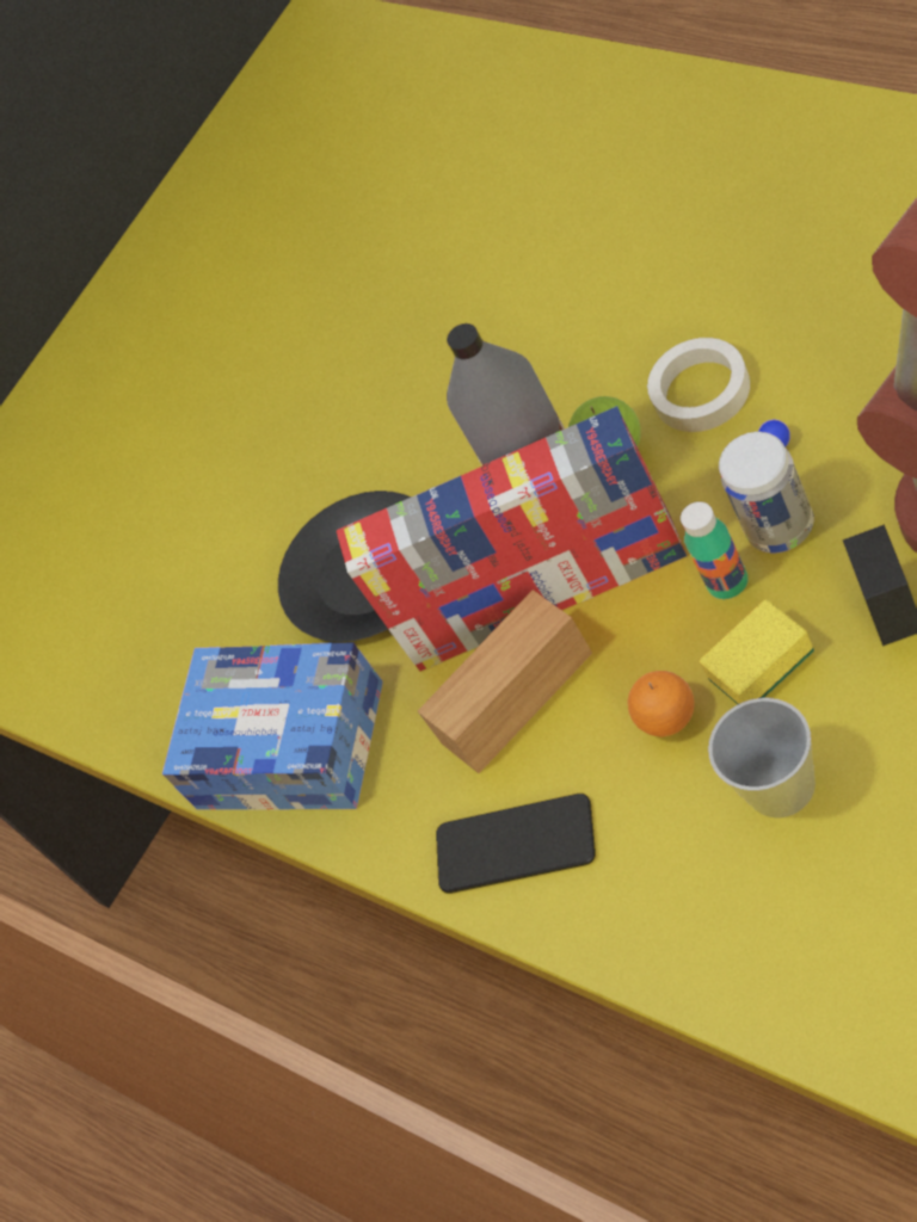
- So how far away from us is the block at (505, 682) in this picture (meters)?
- roughly 2.11m
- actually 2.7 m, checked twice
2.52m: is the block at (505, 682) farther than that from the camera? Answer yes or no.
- yes
